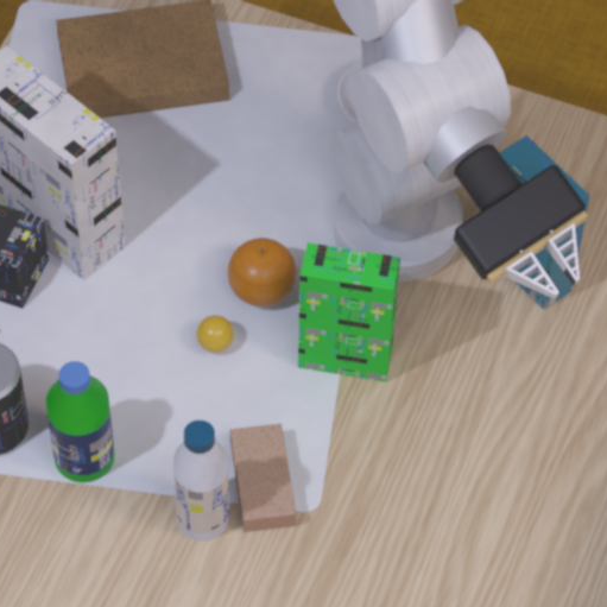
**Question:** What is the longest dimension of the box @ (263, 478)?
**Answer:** 0.4 feet

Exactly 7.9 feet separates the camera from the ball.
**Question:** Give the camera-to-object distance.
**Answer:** 7.9 feet

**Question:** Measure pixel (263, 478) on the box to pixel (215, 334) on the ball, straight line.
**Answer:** 0.6 feet

